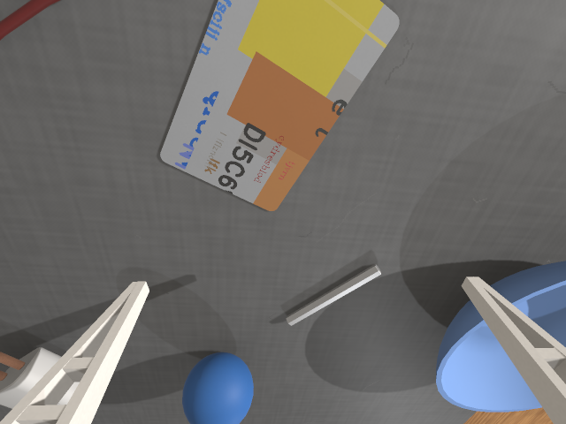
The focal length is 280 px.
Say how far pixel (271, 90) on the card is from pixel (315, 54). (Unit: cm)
1.9 cm
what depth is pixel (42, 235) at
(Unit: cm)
13 cm
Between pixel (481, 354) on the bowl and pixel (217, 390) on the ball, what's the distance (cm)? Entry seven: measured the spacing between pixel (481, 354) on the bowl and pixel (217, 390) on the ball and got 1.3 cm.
About 17.7 cm, going by the photo. Is 1.3 cm a typo?
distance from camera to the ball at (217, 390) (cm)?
15.4 cm
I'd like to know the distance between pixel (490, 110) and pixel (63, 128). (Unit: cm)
16.5 cm
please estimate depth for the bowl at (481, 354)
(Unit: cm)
19 cm
